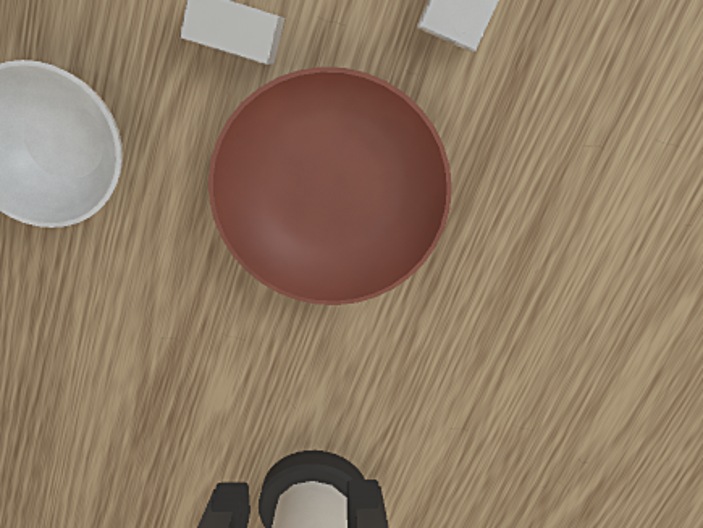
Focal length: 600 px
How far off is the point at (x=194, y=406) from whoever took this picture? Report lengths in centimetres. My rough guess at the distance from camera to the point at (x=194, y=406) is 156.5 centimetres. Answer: 47.8 centimetres
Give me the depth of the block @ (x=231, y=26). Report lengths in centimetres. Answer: 35.2 centimetres
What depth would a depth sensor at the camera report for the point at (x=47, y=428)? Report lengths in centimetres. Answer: 48.9 centimetres
